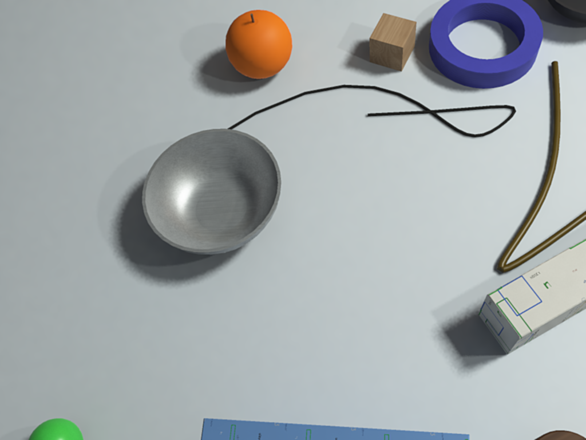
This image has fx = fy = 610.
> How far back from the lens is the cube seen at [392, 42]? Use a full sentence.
The camera sees the cube seen at [392, 42] at a depth of 24.4 in.
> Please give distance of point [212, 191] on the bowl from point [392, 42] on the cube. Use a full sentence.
The vector from point [212, 191] on the bowl to point [392, 42] on the cube has a length of 9.3 in.
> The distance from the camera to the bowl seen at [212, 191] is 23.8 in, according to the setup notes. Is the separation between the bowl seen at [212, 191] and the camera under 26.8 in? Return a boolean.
True
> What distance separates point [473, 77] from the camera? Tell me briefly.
Point [473, 77] sits 24.2 in from the camera.
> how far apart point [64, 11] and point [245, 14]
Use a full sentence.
In the real scene, point [64, 11] and point [245, 14] are separated by 10.4 in, point to point.
